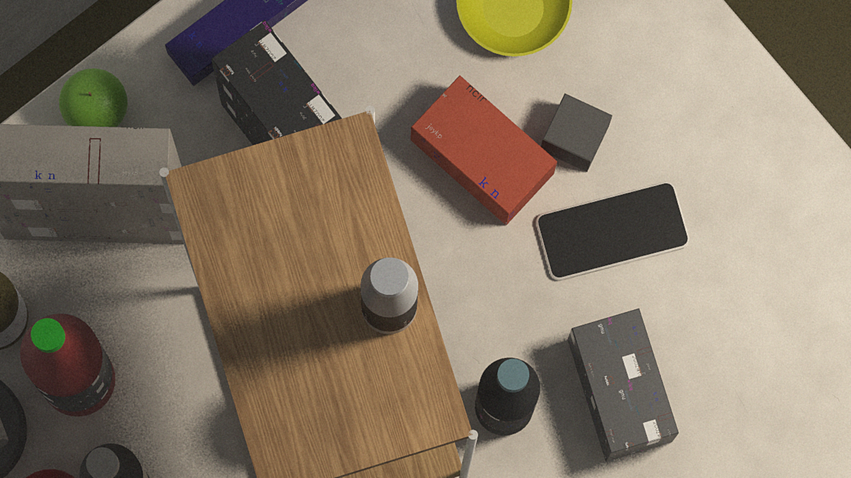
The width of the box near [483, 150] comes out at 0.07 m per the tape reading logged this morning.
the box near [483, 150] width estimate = 0.07 m
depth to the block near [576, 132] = 2.62 m
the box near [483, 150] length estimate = 0.11 m
